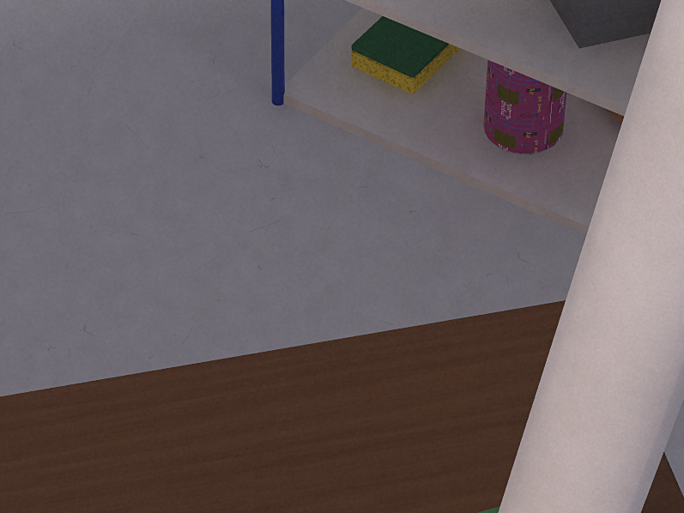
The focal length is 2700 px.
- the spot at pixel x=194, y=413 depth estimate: 123.2 cm.
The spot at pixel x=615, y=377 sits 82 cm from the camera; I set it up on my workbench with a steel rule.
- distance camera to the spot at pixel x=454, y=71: 255.6 cm.
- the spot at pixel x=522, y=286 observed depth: 236.9 cm.
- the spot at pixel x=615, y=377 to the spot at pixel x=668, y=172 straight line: 8.4 cm.
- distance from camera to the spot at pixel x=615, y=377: 82 cm.
